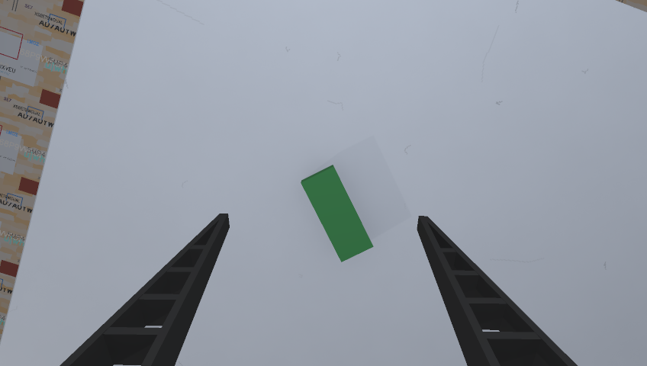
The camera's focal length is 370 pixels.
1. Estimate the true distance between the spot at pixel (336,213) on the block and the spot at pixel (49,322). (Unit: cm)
22.4
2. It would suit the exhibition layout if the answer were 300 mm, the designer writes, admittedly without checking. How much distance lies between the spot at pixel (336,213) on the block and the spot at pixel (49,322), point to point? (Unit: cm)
22.4
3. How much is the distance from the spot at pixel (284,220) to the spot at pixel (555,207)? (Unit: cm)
19.2
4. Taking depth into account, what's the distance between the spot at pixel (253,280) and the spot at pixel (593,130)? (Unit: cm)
26.1
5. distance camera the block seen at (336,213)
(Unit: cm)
24.8
